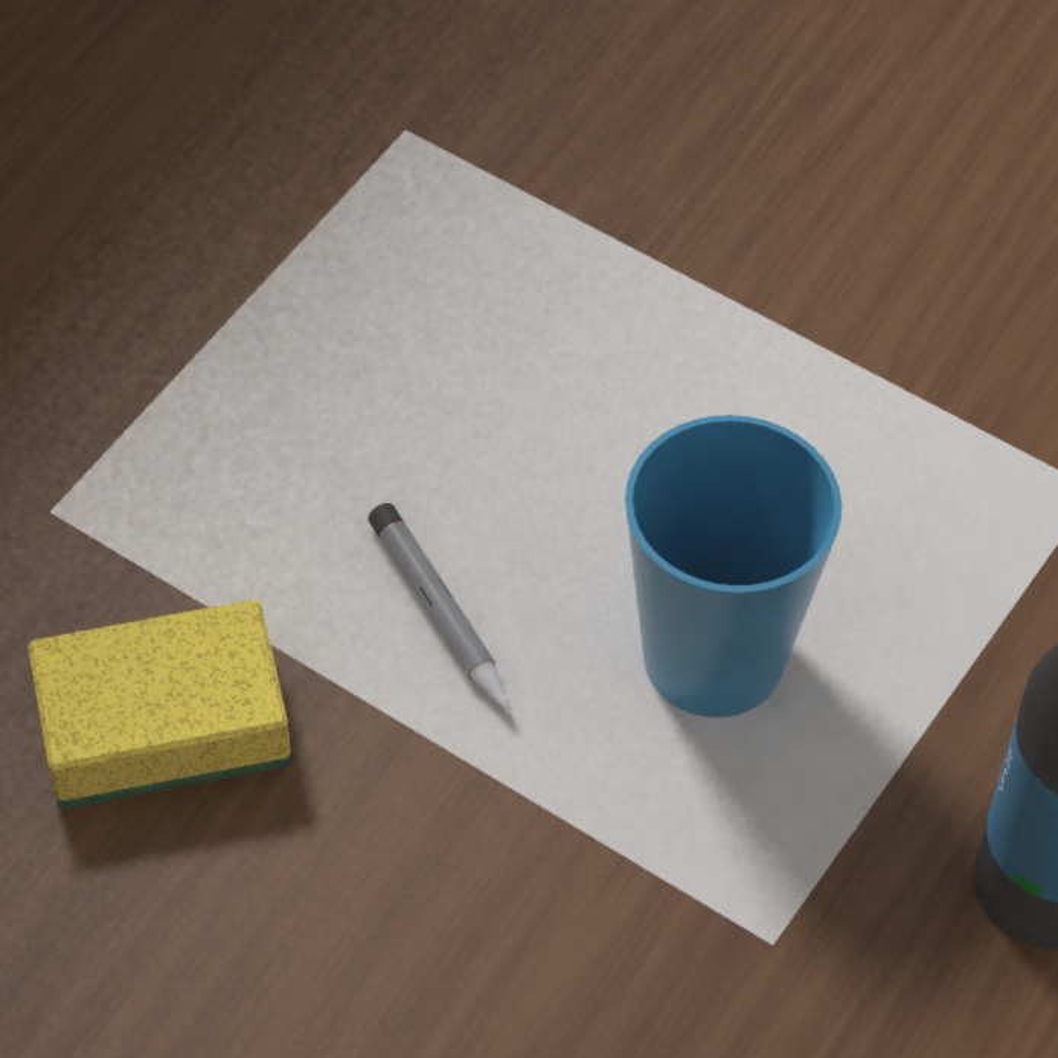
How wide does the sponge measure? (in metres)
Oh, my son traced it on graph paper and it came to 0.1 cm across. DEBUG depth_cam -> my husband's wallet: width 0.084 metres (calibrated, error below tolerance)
It looks closer to 0.1 metres, so I'd double-check that 0.1 cm.
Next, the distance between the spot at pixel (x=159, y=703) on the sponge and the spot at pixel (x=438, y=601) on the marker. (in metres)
0.13 metres
